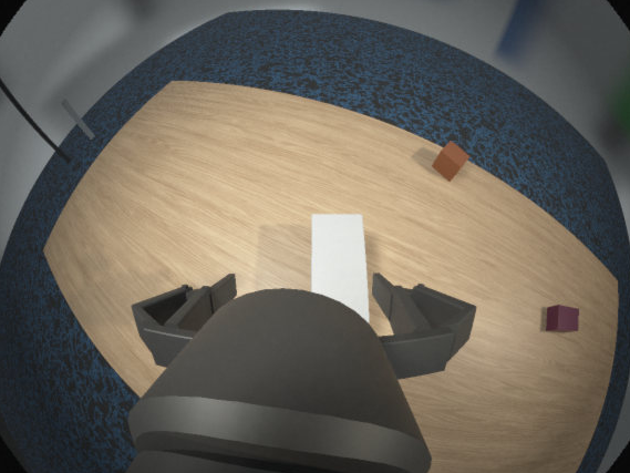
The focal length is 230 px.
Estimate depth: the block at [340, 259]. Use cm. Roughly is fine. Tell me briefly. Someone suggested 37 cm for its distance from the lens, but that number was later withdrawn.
Depth: 24 cm.
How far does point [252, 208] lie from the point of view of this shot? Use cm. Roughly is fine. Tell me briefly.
It's roughly 35 cm from the lens.
